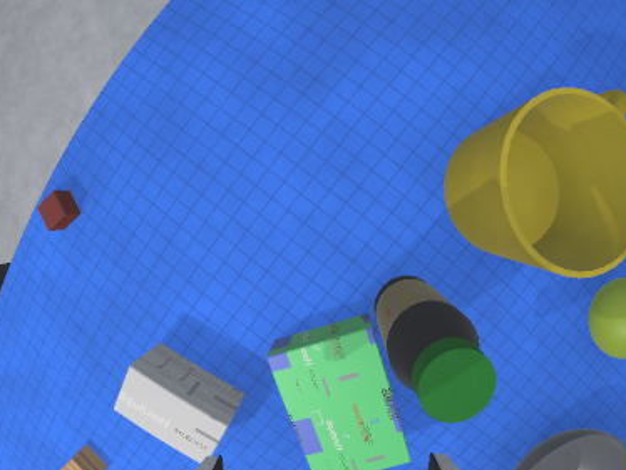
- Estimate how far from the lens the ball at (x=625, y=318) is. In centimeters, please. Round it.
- Roughly 20 cm
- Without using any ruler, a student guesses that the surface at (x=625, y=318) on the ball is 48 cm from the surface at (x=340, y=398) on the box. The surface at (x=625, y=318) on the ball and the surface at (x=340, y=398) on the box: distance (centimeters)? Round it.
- Roughly 19 cm
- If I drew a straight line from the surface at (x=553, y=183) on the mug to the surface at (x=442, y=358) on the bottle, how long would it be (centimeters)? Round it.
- Roughly 18 cm
